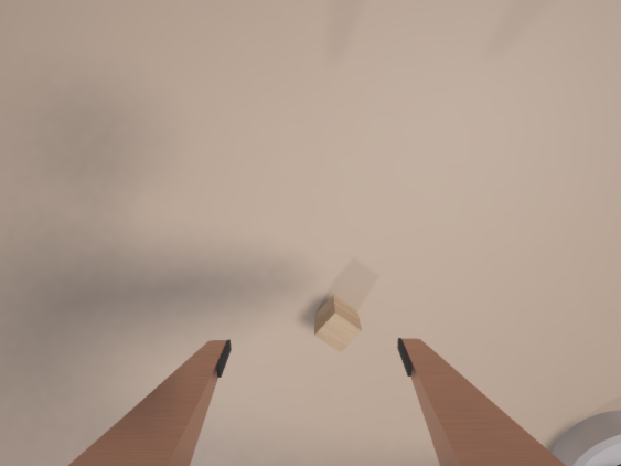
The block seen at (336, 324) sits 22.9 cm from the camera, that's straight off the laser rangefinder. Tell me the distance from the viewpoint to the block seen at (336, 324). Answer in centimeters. 22.9 cm
